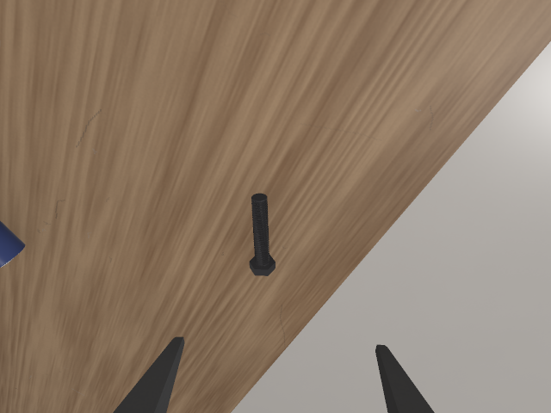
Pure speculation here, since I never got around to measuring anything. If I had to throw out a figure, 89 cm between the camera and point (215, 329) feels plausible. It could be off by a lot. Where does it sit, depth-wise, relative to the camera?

16.5 cm

